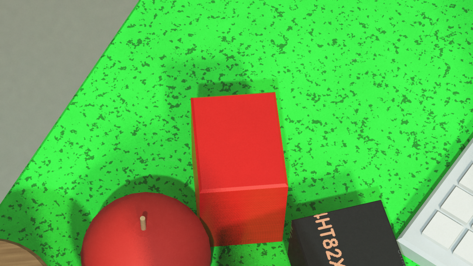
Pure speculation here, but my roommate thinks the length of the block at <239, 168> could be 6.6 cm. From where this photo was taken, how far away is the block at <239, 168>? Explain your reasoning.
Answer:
Real span ≈ 8.1 cm
Opposite edges: (234, 94), (245, 243)
Span in pixels = √((245 - 234)² + (243 - 94)²) = 149 px
Focal length ≈ 1240 px
Distance = focal length · real span / span in pixels = 1240 · 8.1 / 149 = 67.4 cm
